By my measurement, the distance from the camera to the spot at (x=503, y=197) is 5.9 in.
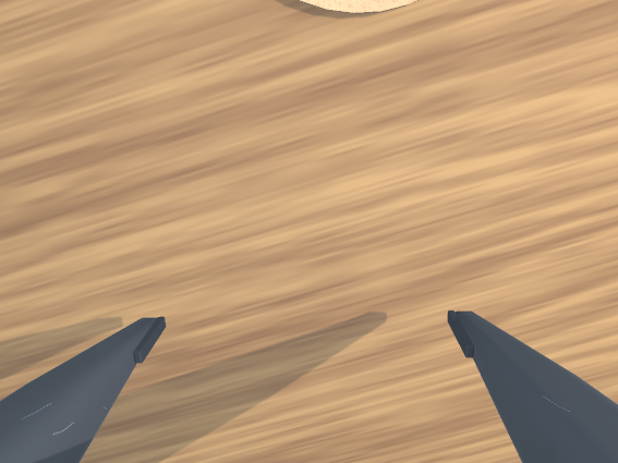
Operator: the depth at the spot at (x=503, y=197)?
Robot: 5.9 in
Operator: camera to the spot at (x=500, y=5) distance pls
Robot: about 5.2 in
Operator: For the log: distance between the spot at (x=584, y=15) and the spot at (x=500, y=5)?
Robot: about 1 in
